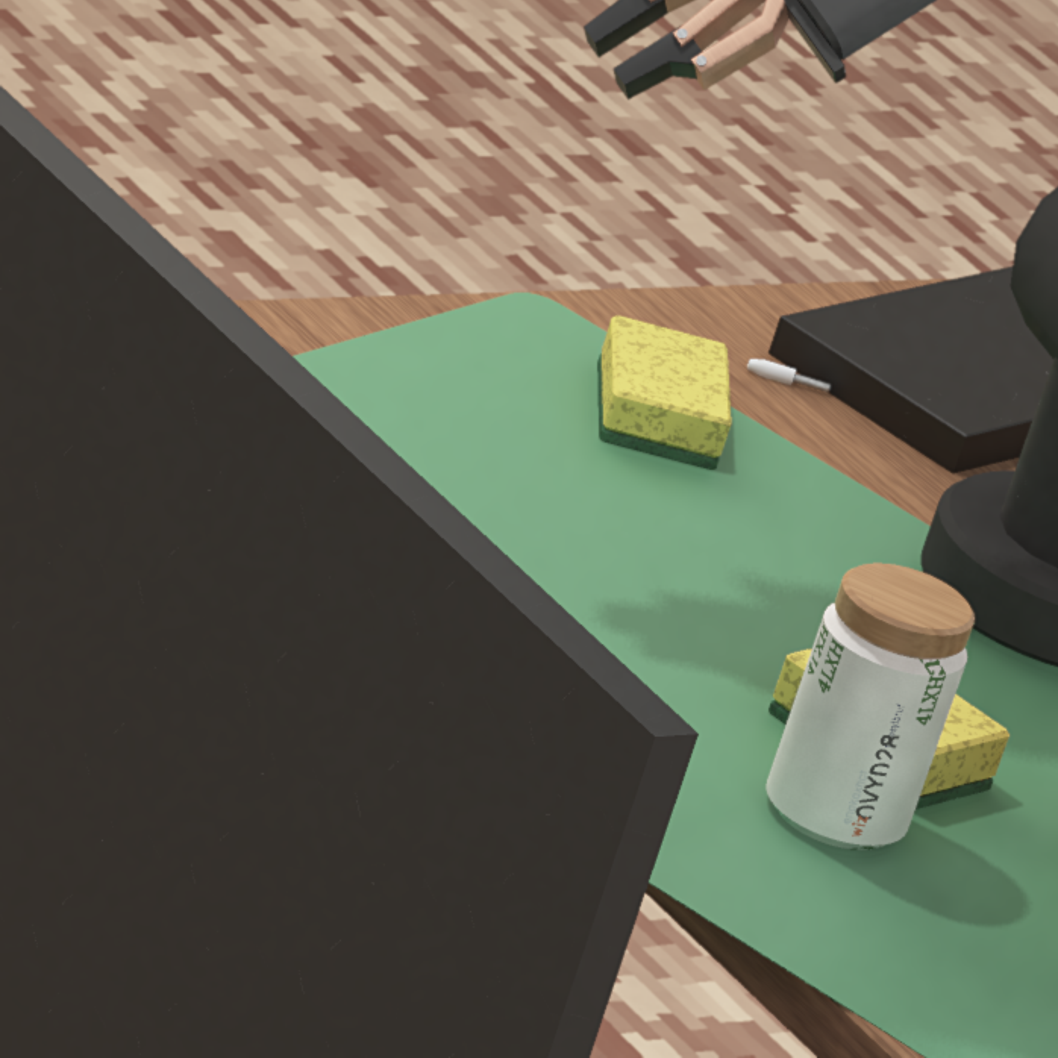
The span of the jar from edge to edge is 0.06 m.
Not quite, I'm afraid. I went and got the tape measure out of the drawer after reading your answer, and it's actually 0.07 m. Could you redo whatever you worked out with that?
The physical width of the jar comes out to 0.07 m.
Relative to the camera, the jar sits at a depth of 4.09 m.
